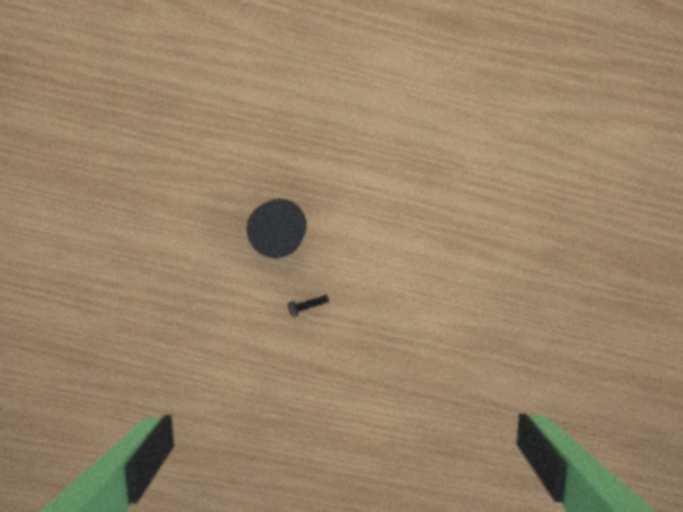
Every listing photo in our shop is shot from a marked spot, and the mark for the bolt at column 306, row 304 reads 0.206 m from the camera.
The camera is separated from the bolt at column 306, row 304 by 0.206 m.
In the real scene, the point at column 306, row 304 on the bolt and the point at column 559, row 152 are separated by 0.145 m, point to point.
